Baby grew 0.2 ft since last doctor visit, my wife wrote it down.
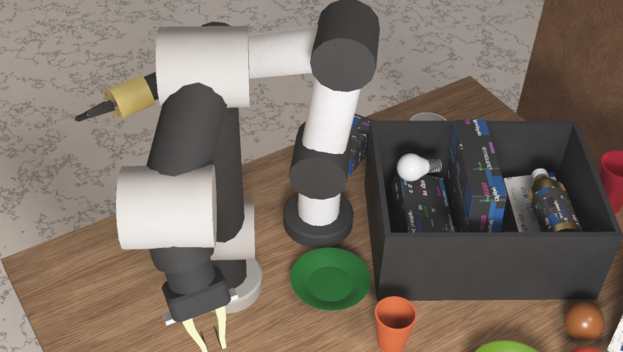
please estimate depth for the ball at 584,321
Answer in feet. 4.6
